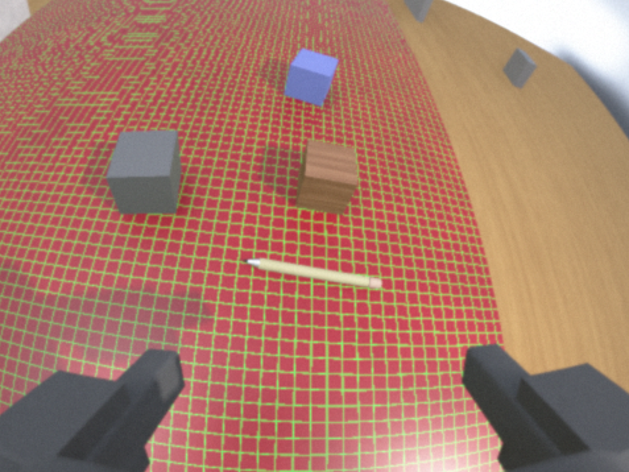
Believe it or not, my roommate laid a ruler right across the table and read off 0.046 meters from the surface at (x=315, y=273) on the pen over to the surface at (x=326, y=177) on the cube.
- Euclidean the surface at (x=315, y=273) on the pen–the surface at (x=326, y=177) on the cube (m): 0.046
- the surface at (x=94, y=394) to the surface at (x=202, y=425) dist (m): 0.09
